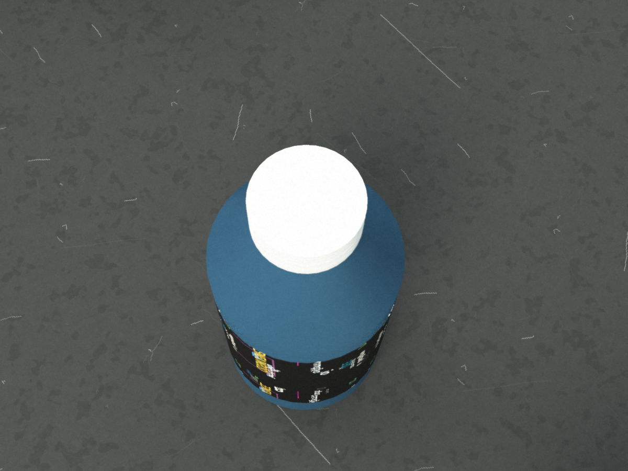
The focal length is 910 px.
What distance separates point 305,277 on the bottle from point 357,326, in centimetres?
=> 2.6 cm
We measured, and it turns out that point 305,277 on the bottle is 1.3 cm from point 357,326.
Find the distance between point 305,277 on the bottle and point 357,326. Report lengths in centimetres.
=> 1.3 cm
